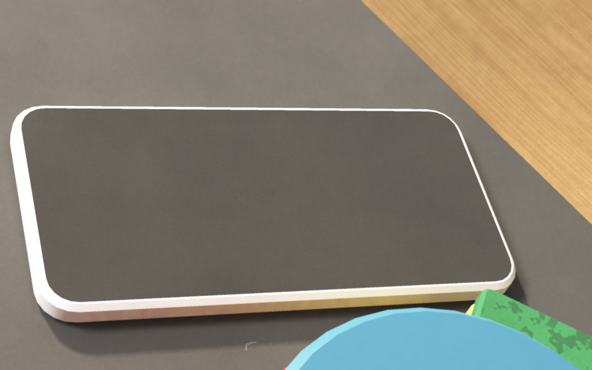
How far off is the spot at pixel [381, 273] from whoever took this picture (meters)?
0.368

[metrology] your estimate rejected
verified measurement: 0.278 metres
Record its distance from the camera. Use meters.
0.278

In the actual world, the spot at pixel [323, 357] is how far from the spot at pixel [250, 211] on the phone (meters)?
0.111

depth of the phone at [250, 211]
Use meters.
0.278

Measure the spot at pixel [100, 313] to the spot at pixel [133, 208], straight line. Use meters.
0.026

